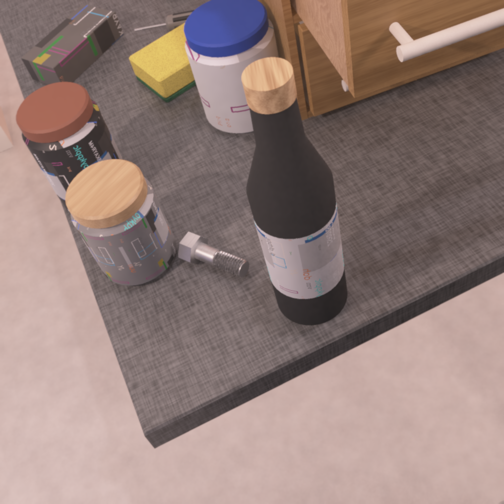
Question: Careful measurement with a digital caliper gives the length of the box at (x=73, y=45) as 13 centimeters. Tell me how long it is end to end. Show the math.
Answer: True span = 13.0 cm (your figure)
Answer: 13.0 cm
